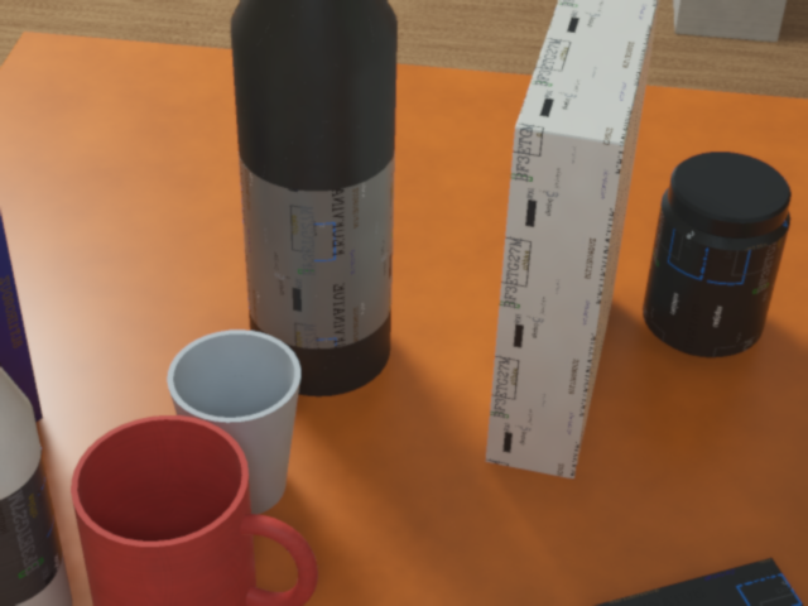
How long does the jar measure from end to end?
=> 12.7 cm
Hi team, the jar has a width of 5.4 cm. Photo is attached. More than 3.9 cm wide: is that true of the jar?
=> yes
